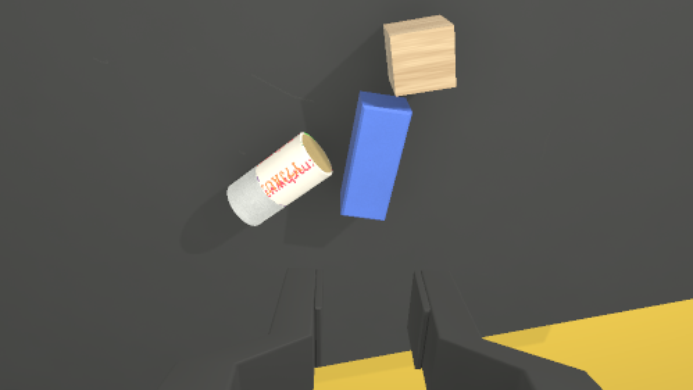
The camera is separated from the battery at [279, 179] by 8 in.
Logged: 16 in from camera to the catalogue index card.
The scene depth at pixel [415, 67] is 7 in.
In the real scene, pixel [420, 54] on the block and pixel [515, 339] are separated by 50 in, point to point.
